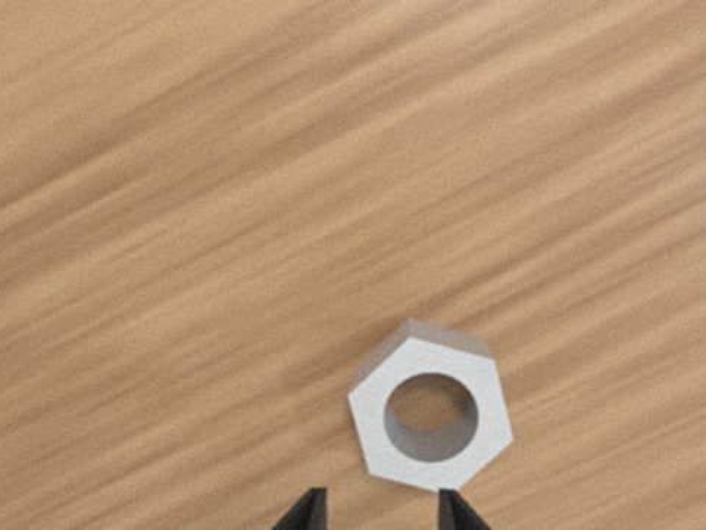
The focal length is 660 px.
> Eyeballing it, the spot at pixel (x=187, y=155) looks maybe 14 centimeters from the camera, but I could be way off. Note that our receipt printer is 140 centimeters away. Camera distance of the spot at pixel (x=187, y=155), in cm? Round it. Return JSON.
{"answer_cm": 18}
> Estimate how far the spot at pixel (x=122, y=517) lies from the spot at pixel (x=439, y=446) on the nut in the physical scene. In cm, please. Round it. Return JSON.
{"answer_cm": 10}
